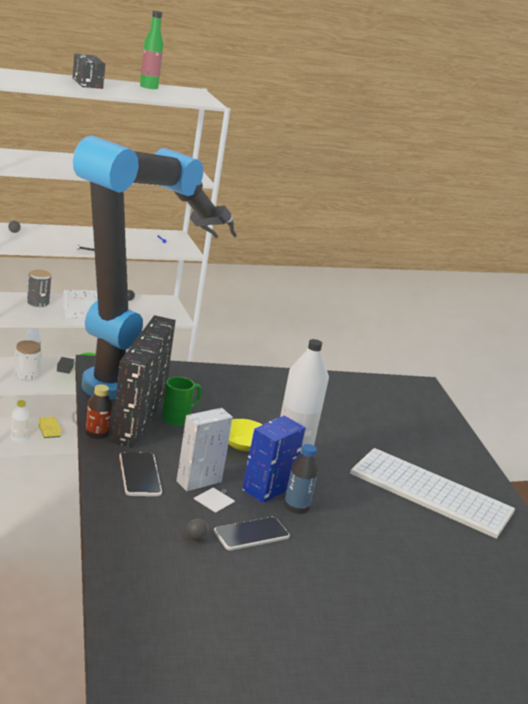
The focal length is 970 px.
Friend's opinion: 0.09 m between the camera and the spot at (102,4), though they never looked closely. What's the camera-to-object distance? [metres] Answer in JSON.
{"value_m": 4.51}
